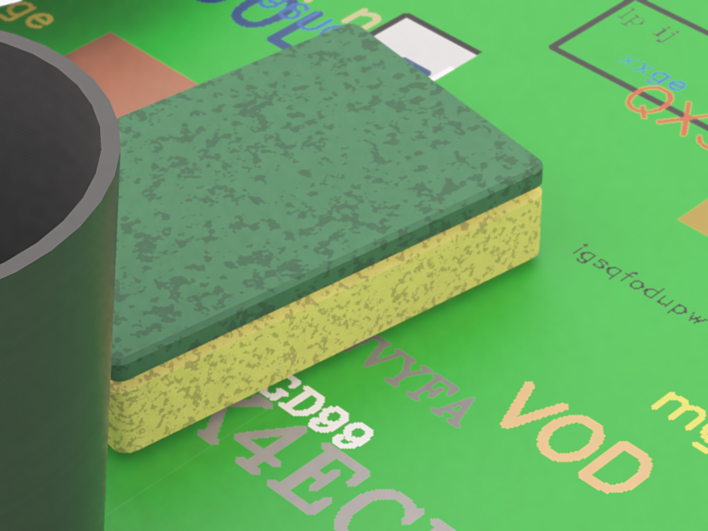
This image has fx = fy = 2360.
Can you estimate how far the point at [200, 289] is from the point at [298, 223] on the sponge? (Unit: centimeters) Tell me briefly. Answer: 2.8 cm or so.
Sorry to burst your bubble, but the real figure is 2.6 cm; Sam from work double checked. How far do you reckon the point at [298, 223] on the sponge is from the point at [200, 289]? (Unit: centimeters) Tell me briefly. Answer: That's given as 2.6 cm.
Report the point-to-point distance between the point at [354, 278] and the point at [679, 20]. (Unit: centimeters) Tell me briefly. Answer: It comes to 13.6 cm.
